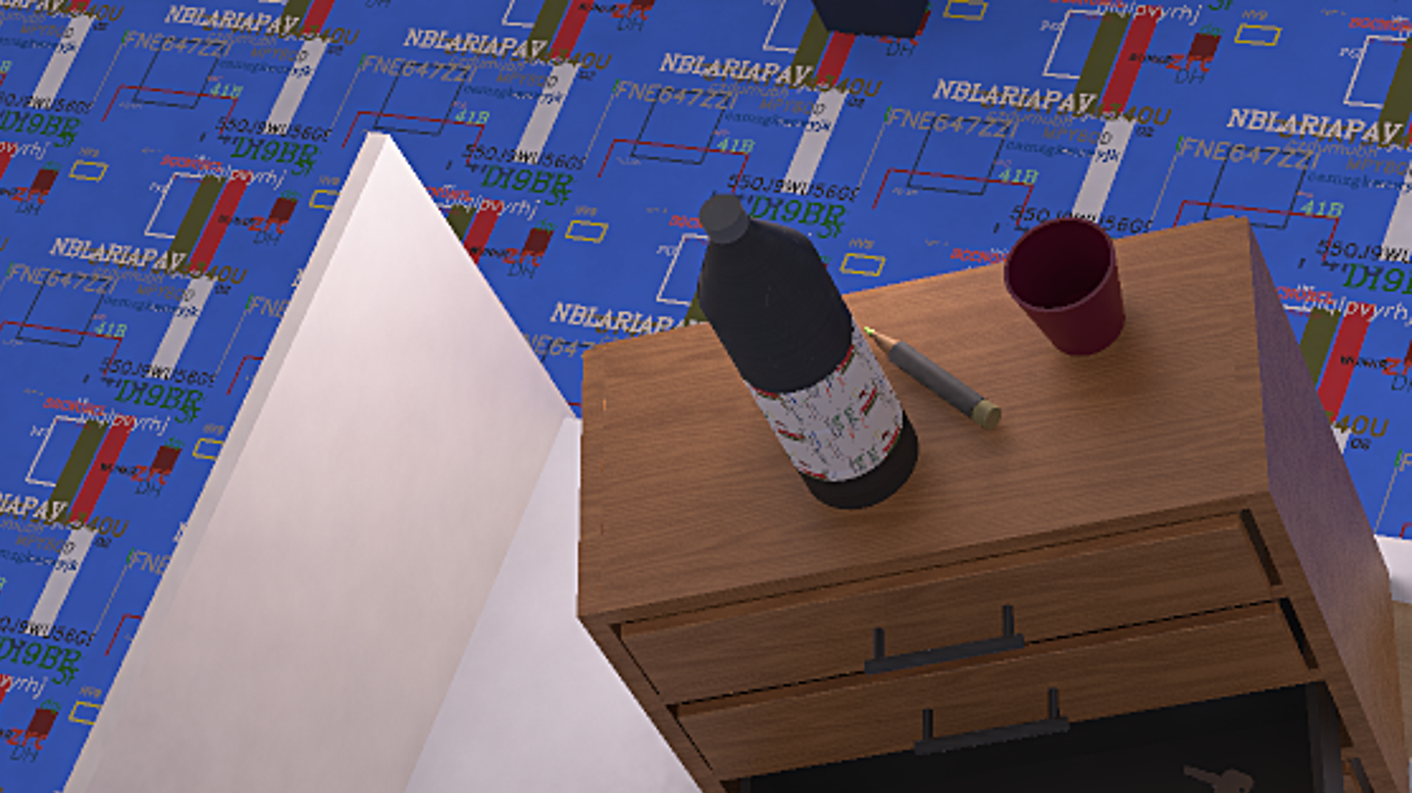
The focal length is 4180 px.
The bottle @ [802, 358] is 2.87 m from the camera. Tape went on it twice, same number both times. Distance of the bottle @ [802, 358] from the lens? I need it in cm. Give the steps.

Depth ≈ 287.0 cm, as given
Answer: 287.0 cm
